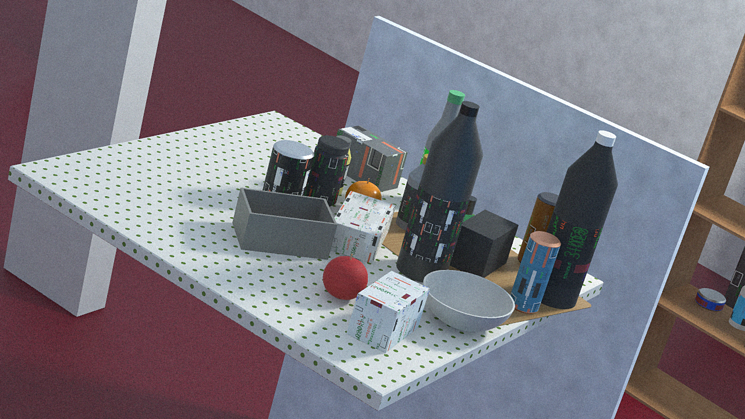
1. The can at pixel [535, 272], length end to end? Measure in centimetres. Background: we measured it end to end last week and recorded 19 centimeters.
19
